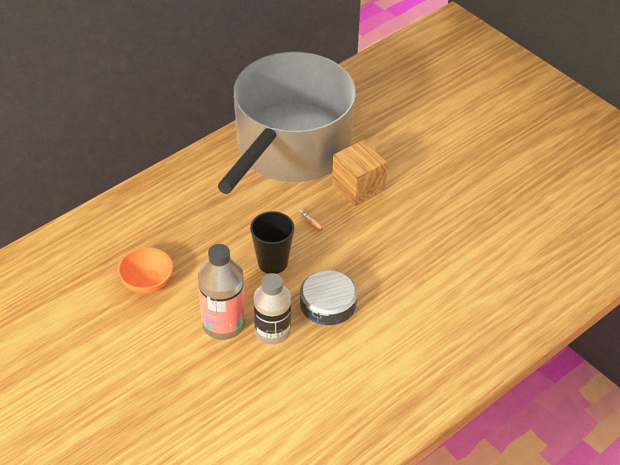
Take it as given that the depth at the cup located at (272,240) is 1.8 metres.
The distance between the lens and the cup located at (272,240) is 1.8 metres.
